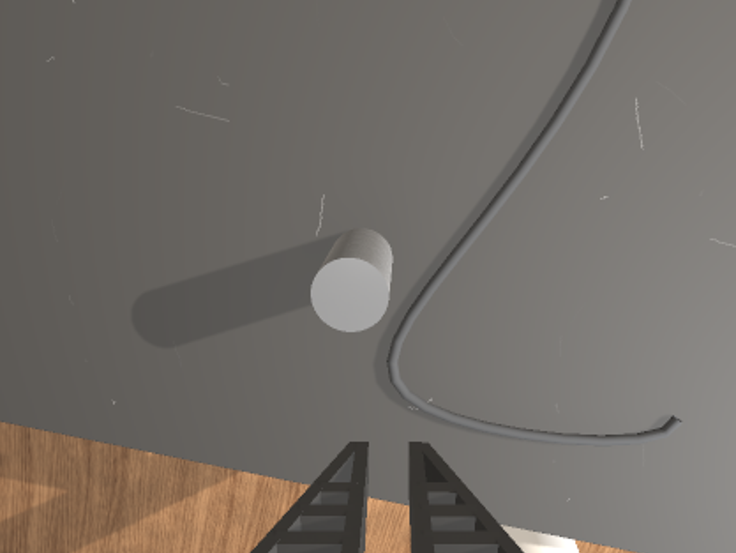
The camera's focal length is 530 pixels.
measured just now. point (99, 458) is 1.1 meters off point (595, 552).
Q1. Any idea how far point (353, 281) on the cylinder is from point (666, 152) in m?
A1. 0.196

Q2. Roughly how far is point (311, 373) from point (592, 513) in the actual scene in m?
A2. 0.224

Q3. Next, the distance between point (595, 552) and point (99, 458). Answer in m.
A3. 1.1

